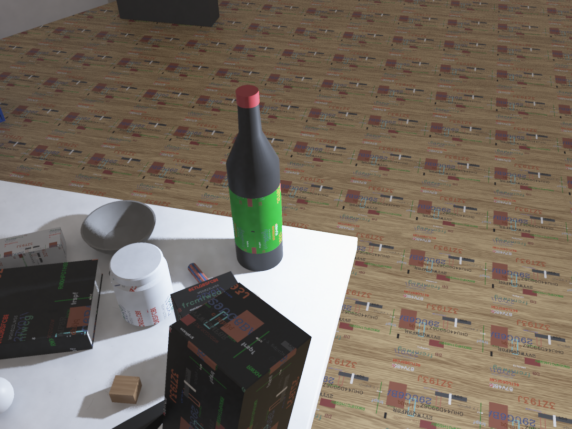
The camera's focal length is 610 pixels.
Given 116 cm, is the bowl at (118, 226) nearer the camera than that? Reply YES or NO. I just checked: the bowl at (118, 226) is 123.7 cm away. NO
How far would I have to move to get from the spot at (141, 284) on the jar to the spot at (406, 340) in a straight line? Around 122 cm
